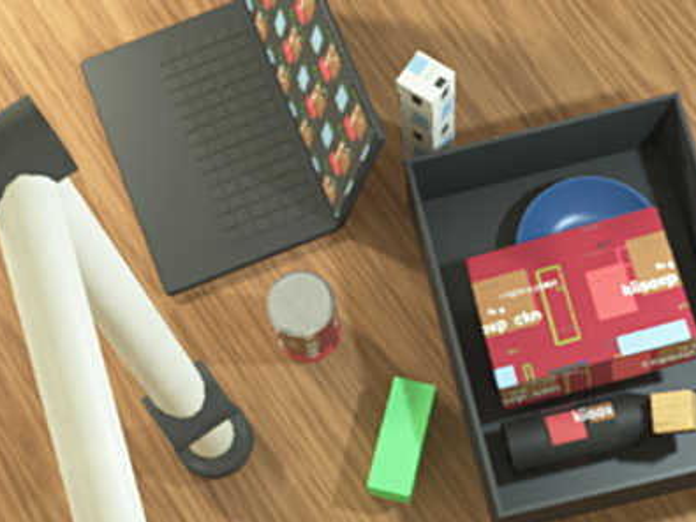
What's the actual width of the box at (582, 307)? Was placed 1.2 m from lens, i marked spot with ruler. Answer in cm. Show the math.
Distance = 120.0 cm (given)
Opposite edges: (484, 333), (678, 282)
Size in the image = √((678 - 484)² + (333 - 282)²) = 201 px
Focal length ≈ 1380 px
Physical size = distance × size in the image / focal length = 120.0 × 201 / 1380 = 17.5 cm
